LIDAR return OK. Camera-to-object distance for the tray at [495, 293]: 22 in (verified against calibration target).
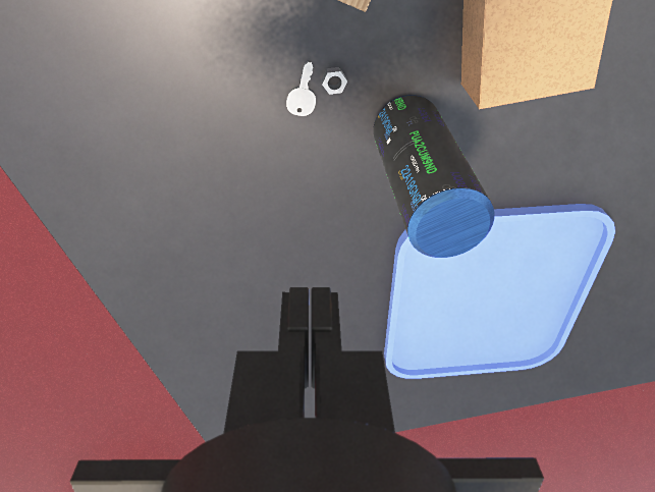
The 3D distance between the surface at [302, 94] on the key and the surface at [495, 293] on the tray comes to 12.2 in.
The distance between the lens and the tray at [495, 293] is 22 in.
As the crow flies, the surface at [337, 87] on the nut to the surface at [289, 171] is 3.3 in.
